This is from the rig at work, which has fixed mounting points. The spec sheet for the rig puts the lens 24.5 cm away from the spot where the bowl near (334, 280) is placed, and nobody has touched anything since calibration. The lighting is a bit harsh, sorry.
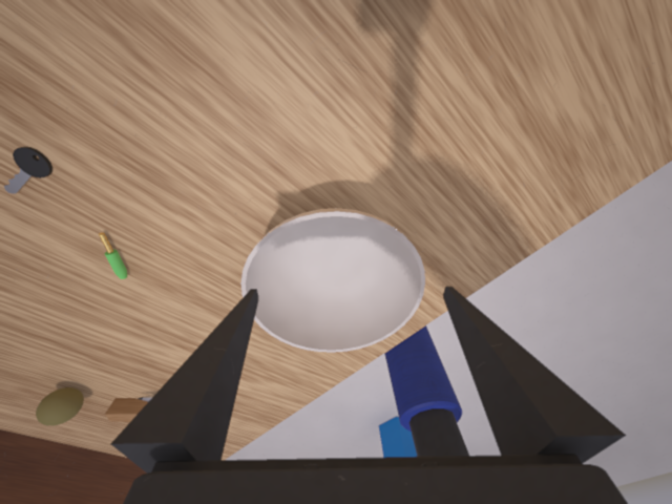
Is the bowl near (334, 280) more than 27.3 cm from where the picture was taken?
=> No.
